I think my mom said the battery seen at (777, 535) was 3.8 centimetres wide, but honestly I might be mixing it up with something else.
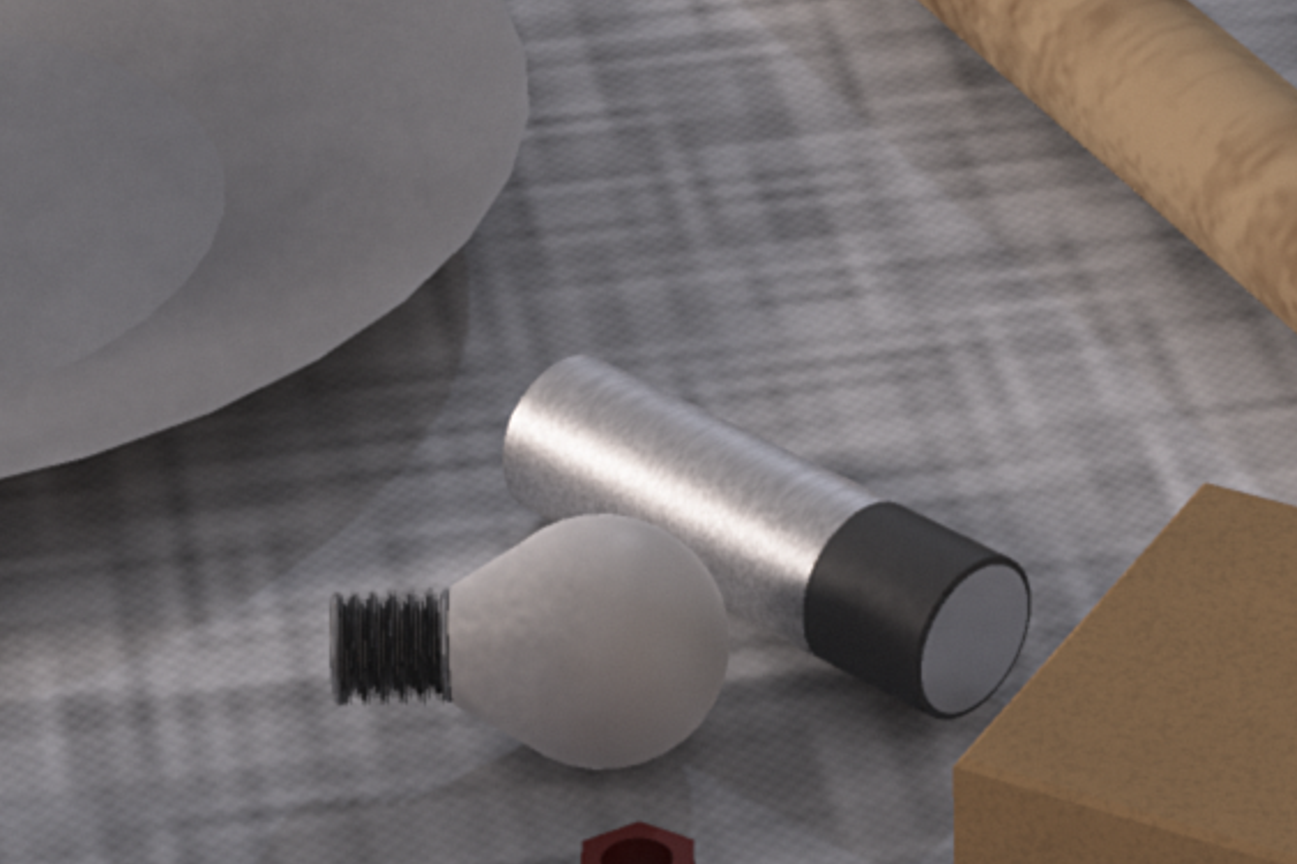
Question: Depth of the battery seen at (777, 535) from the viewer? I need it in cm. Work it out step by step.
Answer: Real size ~ 2.0 cm
Opposite edges: (728, 609), (803, 459)
Apparent size = sqrt((803 - 728)**2 + (609 - 459)**2) = 168 px
Focal length ~ 5620 px
Depth = focal length * real size / apparent size = 5620 * 2.0 / 168 = 66.9 cm
